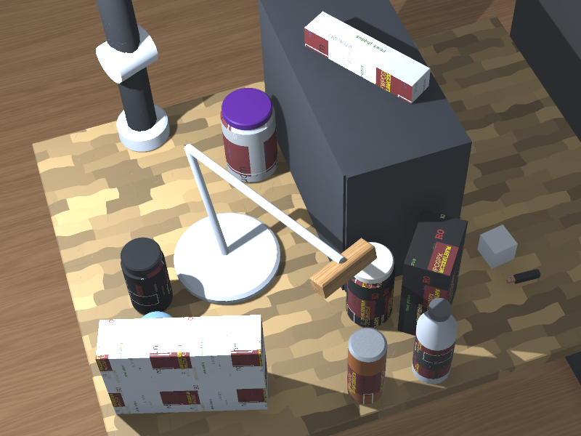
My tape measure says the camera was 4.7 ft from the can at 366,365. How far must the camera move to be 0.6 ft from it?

4.1 ft

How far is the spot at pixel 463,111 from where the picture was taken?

6.1 ft

